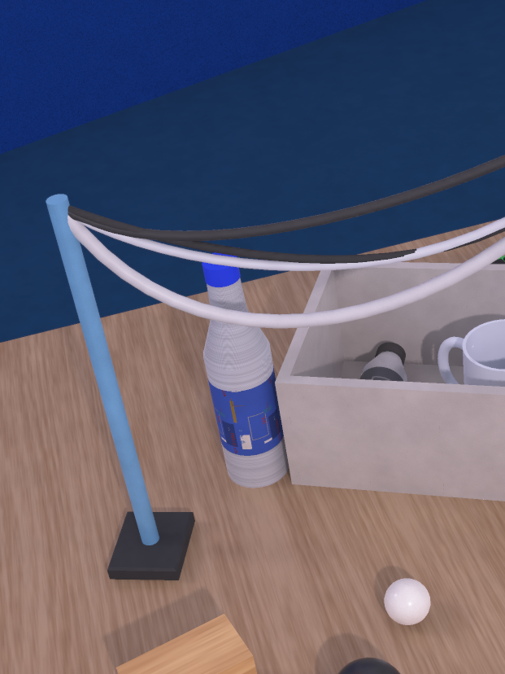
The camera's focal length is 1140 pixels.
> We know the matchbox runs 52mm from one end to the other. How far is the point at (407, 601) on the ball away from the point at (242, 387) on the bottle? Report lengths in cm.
23.6 cm
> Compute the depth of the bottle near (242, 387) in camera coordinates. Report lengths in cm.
99.6 cm
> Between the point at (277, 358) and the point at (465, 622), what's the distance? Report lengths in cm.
41.1 cm
